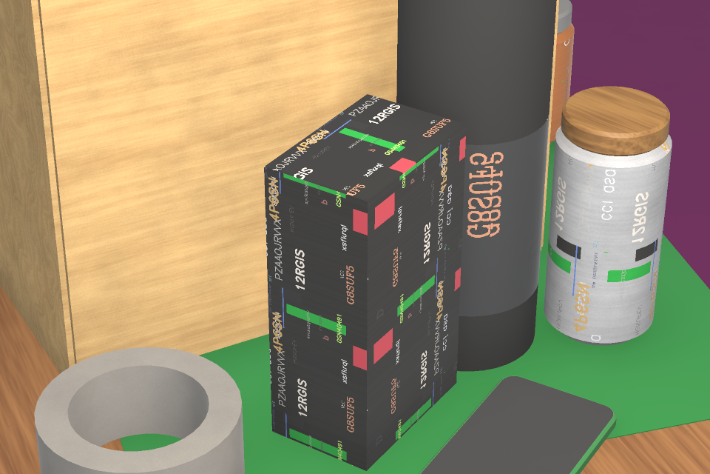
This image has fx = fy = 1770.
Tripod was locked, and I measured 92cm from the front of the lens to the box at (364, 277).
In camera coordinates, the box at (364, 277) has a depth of 92cm.
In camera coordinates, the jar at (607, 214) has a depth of 103.4cm.
